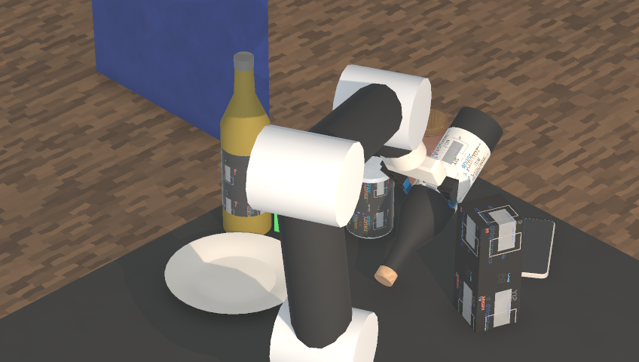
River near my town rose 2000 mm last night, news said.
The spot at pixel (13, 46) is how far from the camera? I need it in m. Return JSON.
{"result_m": 5.3}
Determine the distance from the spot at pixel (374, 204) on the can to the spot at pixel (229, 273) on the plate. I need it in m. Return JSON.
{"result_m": 0.25}
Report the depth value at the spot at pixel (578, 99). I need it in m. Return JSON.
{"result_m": 5.07}
